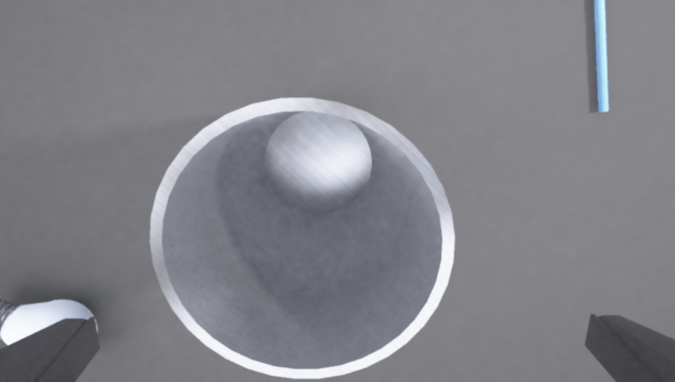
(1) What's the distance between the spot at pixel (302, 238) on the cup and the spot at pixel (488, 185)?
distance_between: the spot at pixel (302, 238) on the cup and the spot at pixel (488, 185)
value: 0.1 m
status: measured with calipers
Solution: 0.1 m
